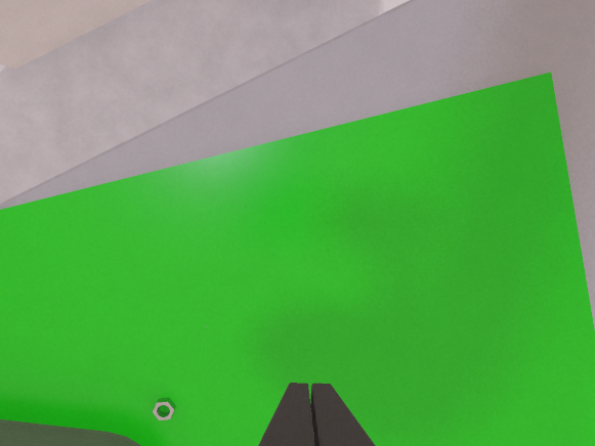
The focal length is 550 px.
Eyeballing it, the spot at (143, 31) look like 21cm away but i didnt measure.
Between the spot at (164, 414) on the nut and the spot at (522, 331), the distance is 25.4cm.
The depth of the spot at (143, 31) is 114.9cm.
